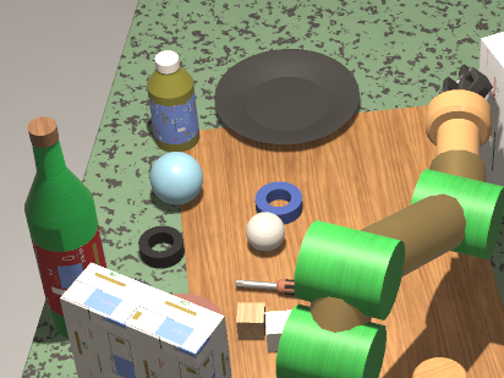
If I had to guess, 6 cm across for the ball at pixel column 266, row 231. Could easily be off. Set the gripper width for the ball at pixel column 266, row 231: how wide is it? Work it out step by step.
Distance ≈ 189.1 cm
Edges: (246, 231), (284, 231)
Span in the image = 284 - 246 = 38 px
Focal length ≈ 1550 px
True span = distance * span in the image / focal length = 189.1 * 38 / 1550 = 4.6 cm
